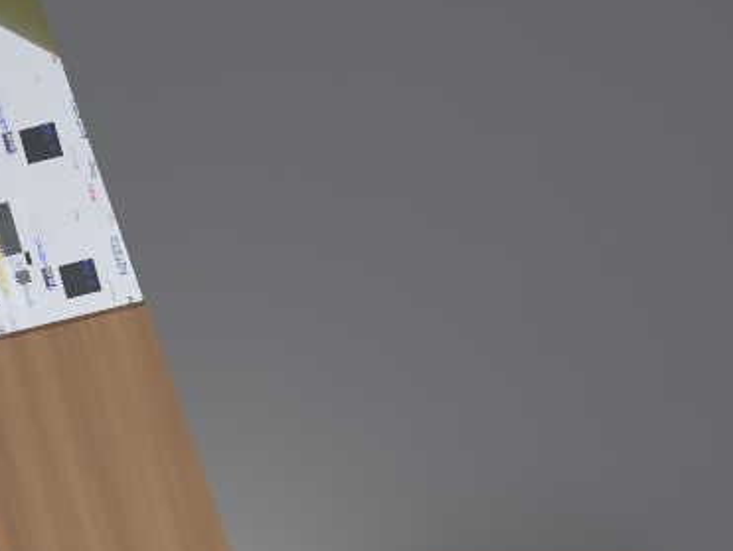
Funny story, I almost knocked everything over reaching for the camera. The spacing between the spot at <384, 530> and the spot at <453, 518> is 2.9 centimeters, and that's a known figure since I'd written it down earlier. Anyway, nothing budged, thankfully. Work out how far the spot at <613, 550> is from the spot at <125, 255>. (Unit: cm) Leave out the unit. 117.3
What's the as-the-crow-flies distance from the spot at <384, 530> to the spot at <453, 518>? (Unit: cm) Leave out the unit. 2.9
